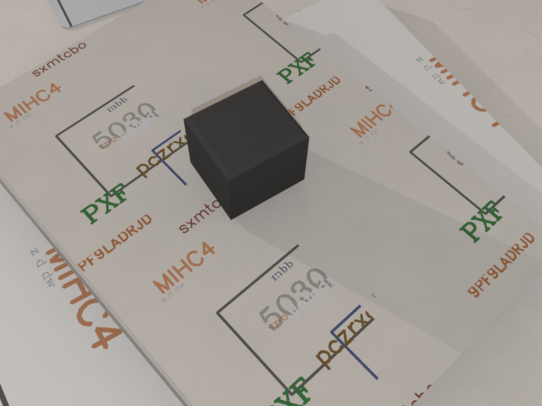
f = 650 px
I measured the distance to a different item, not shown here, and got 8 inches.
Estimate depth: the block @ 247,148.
8 inches
